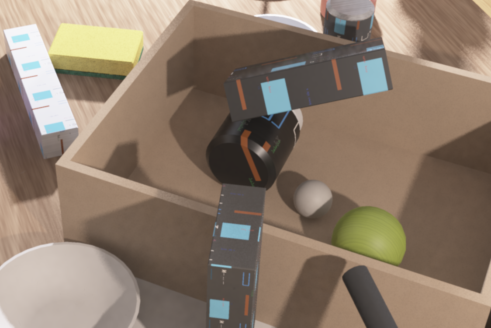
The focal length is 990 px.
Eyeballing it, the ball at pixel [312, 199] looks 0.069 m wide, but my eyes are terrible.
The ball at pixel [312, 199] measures 0.039 m across.
